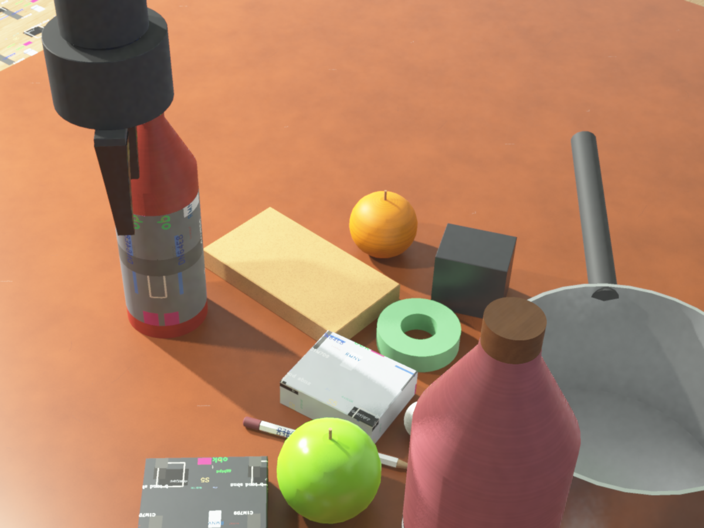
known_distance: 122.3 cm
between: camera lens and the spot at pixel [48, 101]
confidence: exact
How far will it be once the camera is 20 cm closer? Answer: 102.3 cm
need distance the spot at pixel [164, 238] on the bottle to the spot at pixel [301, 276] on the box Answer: 15.1 cm
